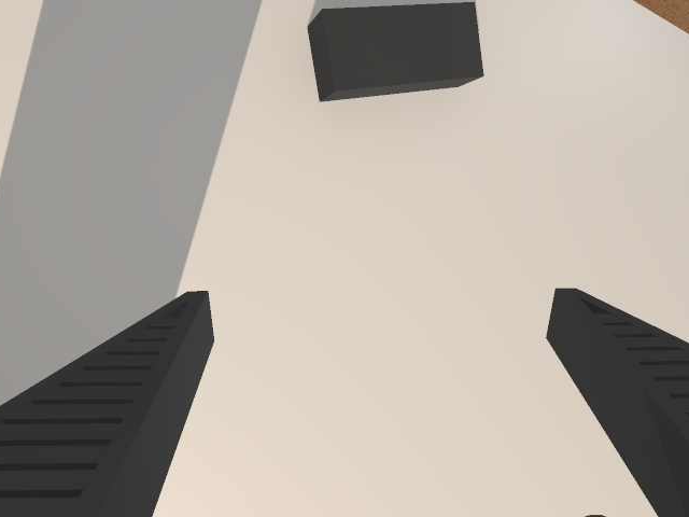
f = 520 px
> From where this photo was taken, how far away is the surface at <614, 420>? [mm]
92 mm or so.
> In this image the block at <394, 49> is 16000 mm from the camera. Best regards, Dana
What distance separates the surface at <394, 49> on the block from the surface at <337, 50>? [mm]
I get 27 mm.
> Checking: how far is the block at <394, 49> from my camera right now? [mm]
16000 mm can't be right. It looks like about 233 mm.
